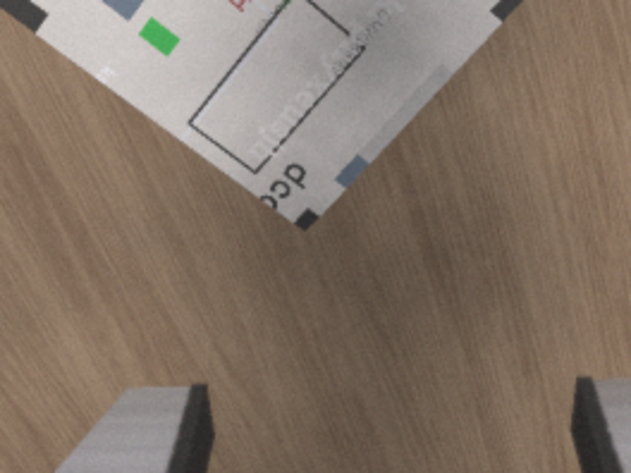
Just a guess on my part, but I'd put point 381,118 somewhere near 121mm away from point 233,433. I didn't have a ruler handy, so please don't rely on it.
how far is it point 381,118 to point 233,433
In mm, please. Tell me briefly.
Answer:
approx 169mm
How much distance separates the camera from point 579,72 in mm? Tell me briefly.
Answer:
Roughly 306mm from the viewpoint.
